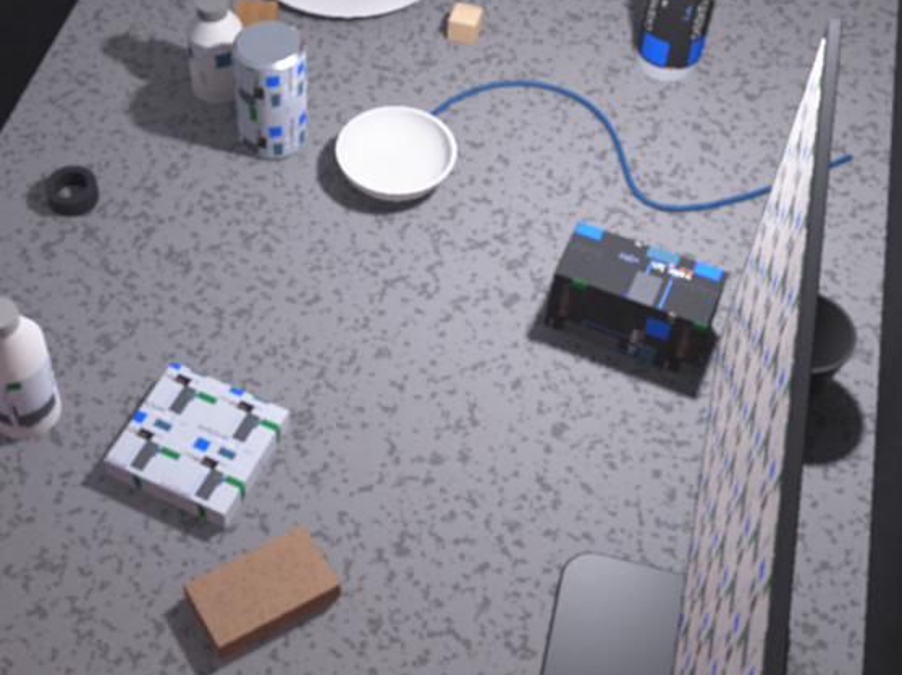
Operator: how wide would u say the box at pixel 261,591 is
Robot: That'd be about 0.062 m.
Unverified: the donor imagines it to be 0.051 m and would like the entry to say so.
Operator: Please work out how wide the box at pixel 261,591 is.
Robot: Something like 0.062 m.
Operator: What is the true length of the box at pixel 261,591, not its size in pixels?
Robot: Somewhere around 0.102 m.
